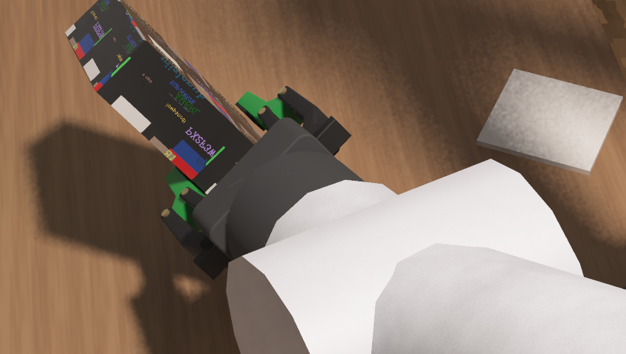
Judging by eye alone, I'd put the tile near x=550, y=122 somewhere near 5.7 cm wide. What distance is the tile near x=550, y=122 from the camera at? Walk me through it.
Real size: about 7.3 cm
Opposite edges: (495, 105), (606, 136)
Size in the image = sqrt((606 - 495)^2 + (136 - 105)^2) = 115 px
Focal length: about 1700 px
Distance = focal length * real size / size in the image = 1700 * 7.3 / 115 = 107.9 cm
